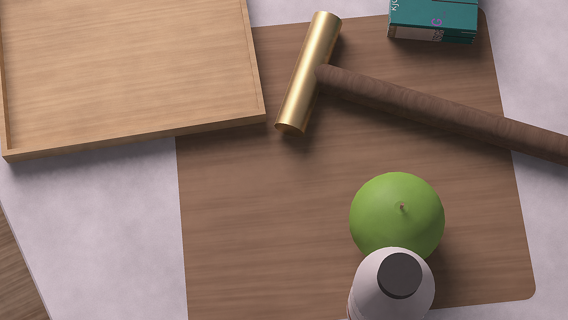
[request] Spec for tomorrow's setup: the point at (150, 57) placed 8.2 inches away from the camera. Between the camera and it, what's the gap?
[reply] 34.8 inches or so.
